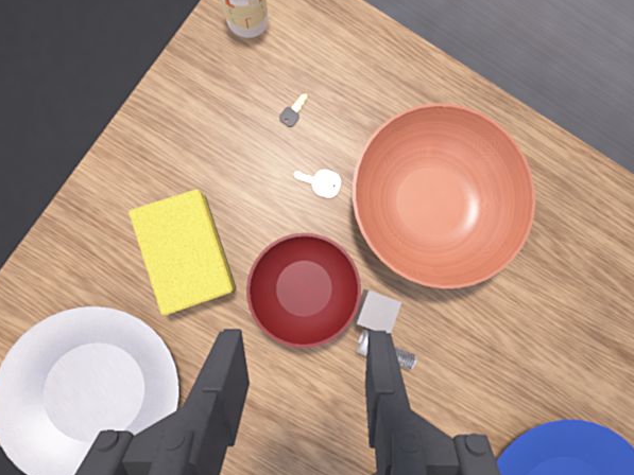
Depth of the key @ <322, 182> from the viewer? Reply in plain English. 15.8 in from the camera.
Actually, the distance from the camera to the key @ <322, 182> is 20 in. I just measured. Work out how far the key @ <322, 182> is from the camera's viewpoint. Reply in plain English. Using the given value, 20 in.
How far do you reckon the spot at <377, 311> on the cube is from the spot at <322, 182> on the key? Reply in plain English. 7.1 in
